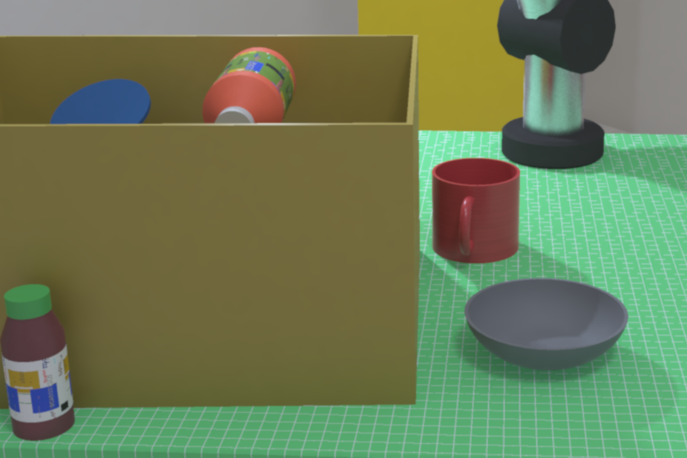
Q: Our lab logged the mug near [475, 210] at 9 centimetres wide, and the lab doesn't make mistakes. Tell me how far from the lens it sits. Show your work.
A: Physical size ~ 9.0 cm (your figure)
Opposite edges: (432, 210), (518, 210)
Size in pixels = 518 - 432 = 86 px
Focal length ~ 1130 px
Distance = focal length * physical size / size in pixels = 1130 * 9.0 / 86 = 118.3 cm
